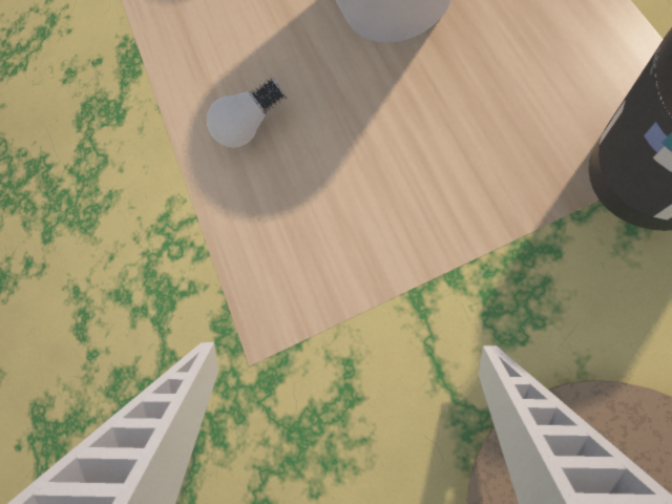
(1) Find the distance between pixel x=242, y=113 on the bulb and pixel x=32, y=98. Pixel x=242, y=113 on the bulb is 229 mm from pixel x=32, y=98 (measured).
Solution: 229 mm
